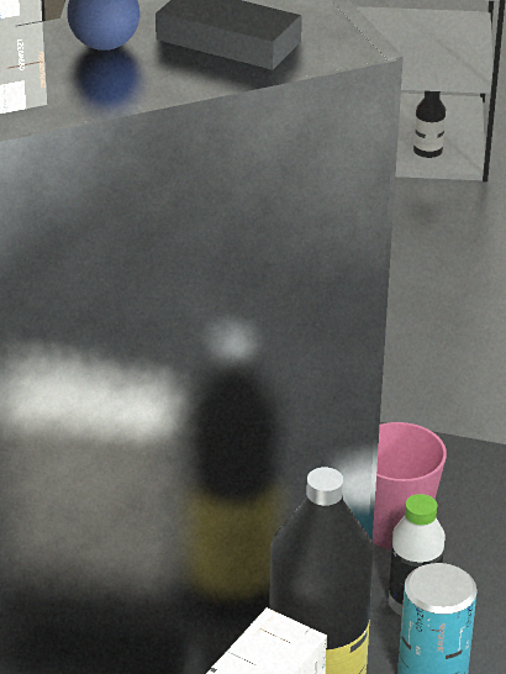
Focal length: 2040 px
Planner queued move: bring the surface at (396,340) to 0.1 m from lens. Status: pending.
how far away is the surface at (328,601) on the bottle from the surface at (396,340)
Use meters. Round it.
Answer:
1.8
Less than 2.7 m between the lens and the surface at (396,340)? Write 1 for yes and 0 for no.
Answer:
0
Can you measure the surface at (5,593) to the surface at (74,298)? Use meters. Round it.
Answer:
0.3
